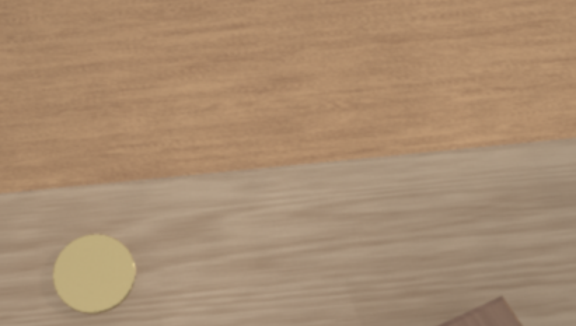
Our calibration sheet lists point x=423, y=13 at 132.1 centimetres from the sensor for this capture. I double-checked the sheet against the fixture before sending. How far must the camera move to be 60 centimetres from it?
72.1 centimetres.
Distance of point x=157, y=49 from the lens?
About 120.4 centimetres.
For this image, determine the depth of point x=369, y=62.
About 125 centimetres.
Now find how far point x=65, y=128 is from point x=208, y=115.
About 25.2 centimetres.
